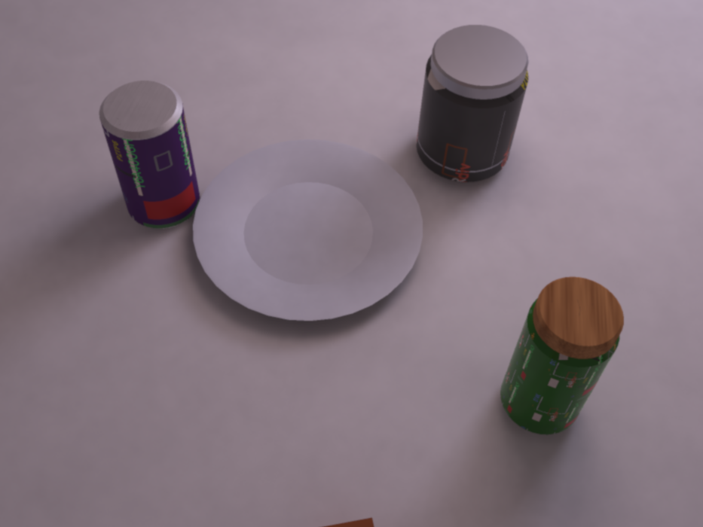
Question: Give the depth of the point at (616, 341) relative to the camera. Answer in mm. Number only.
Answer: 554

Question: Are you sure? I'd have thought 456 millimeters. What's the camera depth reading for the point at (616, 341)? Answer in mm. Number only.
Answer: 554

